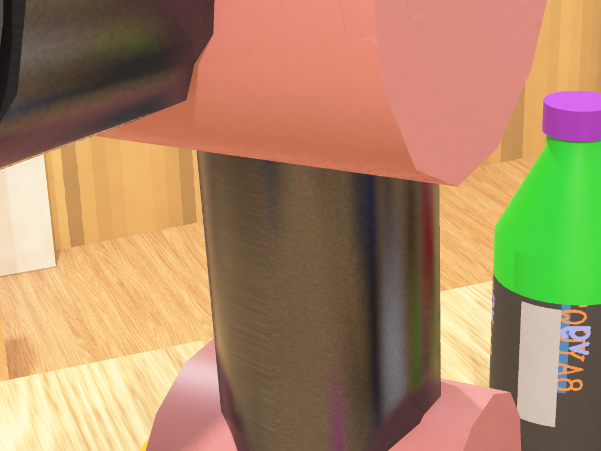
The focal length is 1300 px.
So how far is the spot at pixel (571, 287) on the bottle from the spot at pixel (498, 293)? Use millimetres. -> 39mm
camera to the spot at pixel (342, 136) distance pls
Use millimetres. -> 174mm
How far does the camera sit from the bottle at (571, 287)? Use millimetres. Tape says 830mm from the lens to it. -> 830mm
